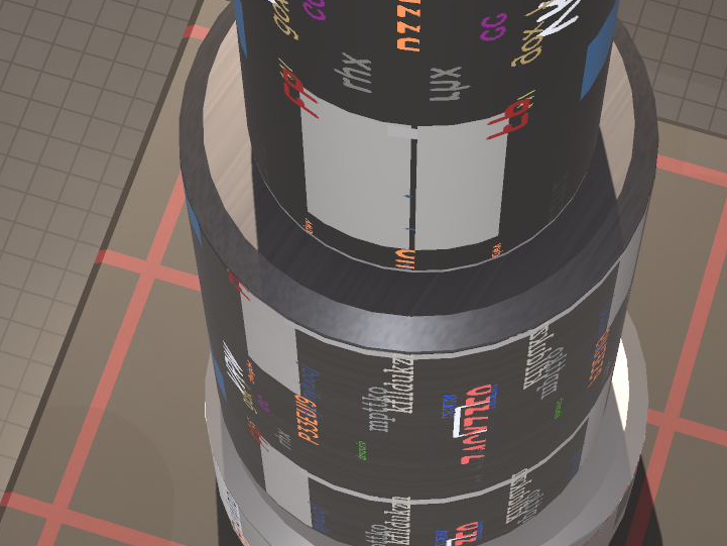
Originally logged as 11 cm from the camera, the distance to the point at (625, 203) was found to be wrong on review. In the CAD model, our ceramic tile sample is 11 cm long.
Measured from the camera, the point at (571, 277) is 39.8 cm away.
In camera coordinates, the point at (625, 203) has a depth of 40.2 cm.
